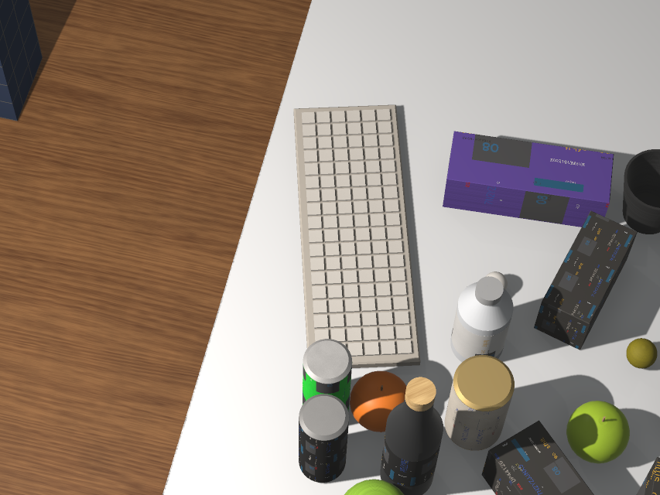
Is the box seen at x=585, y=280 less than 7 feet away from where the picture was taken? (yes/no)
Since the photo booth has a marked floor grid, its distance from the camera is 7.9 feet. no
